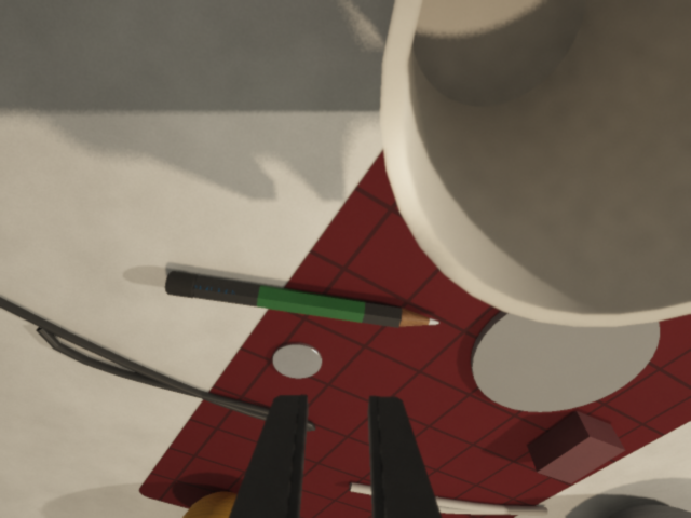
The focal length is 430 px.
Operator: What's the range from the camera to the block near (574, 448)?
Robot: 0.24 m
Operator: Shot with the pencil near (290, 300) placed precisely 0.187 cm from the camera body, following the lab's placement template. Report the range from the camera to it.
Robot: Roughly 0.187 m. The 0.187 cm figure must have the wrong number or unit.
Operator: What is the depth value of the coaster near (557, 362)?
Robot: 0.217 m
